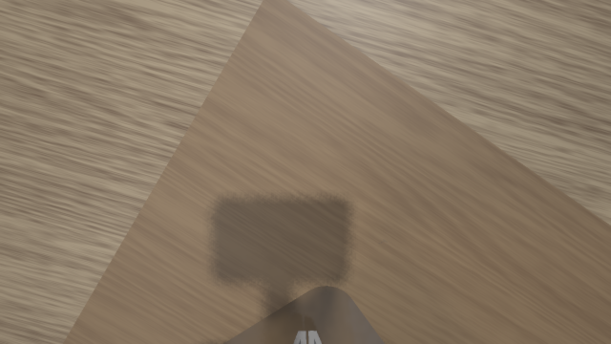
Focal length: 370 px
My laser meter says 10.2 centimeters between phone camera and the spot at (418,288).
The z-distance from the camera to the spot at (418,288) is 10.2 centimeters.
